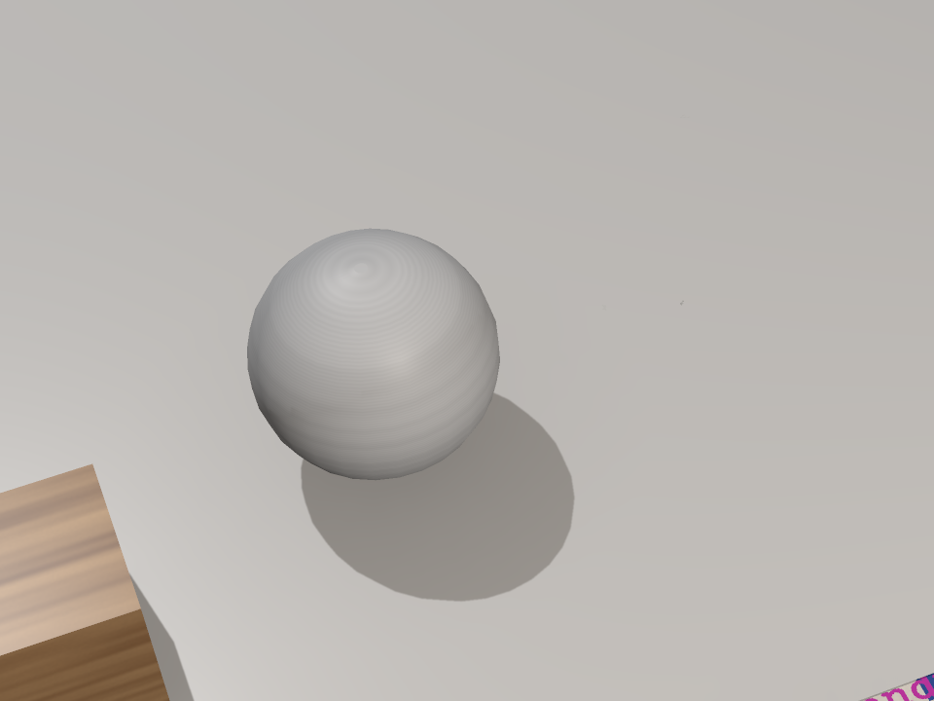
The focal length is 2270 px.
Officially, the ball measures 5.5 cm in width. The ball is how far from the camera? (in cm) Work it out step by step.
True size = 5.5 cm (your figure)
Endpoints: (247, 354), (499, 354)
Apparent size = 499 - 247 = 252 px
Distance = focal length × true size / apparent size = 2270 × 5.5 / 252 = 49.5 cm
